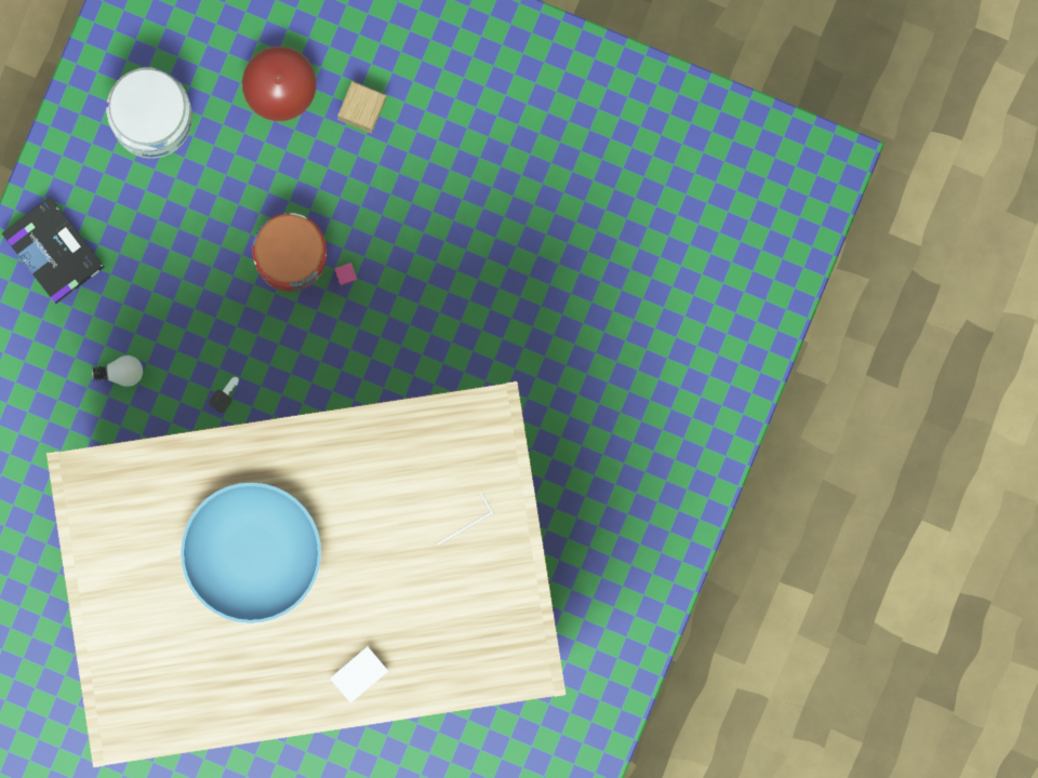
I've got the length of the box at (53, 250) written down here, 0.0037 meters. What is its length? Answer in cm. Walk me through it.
0.0037 meters can't be right, so I'll go by the picture.
Distance ≈ 387.1 cm
Endpoints: (26, 215), (79, 285)
Apparent span = sqrt((79 - 26)^2 + (285 - 215)^2) = 88 px
Focal length ≈ 3640 px
True span = distance * apparent span / focal length = 387.1 * 88 / 3640 = 9.4 cm
